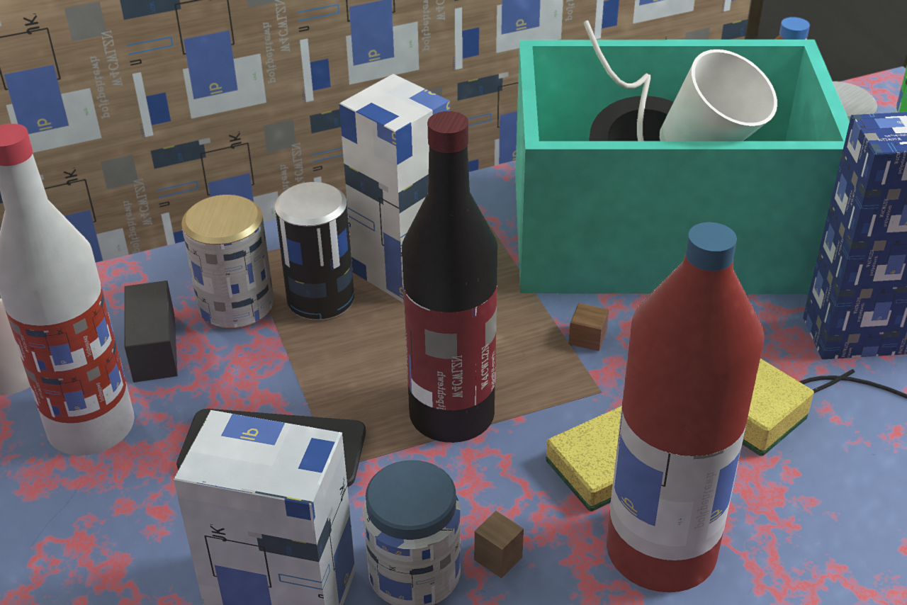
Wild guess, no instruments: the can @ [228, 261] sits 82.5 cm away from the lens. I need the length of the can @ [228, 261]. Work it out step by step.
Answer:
Depth ≈ 115.2 cm
Edges: (218, 195), (237, 327)
Size in the image = √((237 − 218)² + (327 − 195)²) = 133 px
Focal length ≈ 1220 px
Physical size = depth × size in the image ÷ focal length = 115.2 × 133 ÷ 1220 = 12.6 cm
